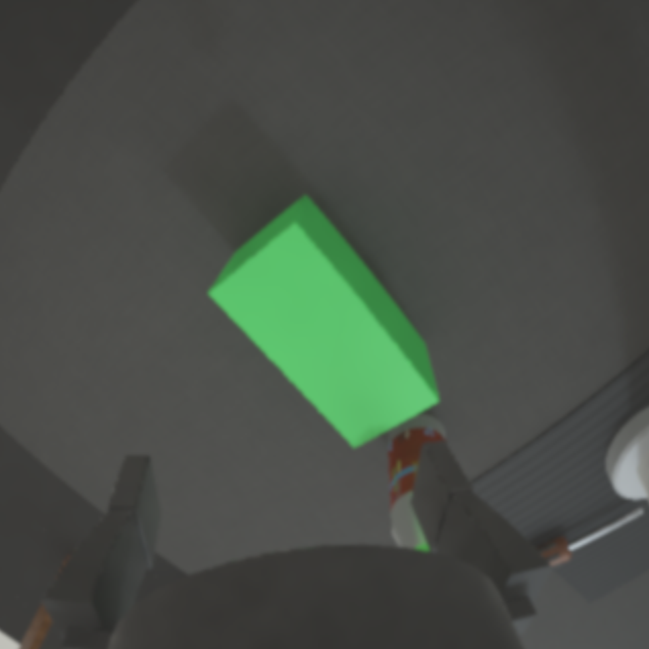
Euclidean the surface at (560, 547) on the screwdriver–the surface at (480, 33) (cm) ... 40.5
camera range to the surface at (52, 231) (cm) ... 27.8
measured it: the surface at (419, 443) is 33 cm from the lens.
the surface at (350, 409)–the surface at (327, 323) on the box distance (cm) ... 5.7
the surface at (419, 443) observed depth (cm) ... 33
